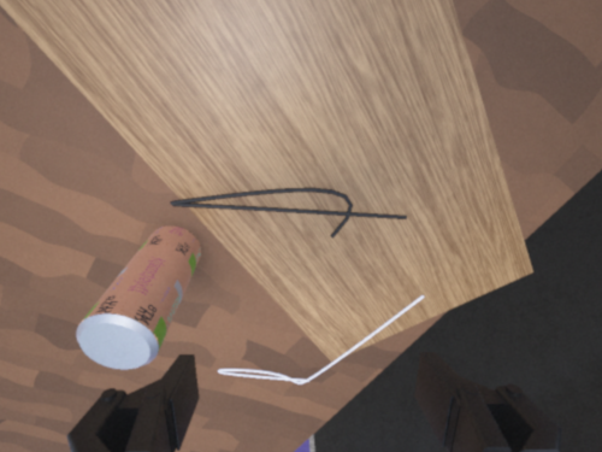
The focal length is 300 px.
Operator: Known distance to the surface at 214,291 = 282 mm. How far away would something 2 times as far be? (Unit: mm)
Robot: Going by the figure you gave, it's 564 mm.
